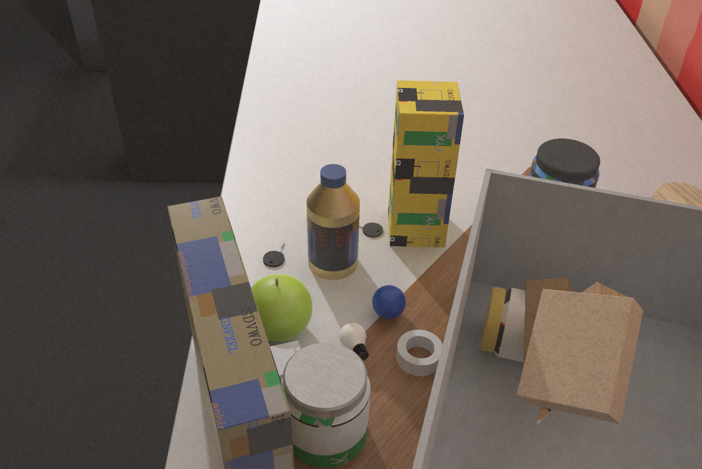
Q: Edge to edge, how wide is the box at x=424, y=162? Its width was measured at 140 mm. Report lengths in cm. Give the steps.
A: Physical span ≈ 14.0 cm (given)
No estimate is needed, so the answer is 14.0 cm.
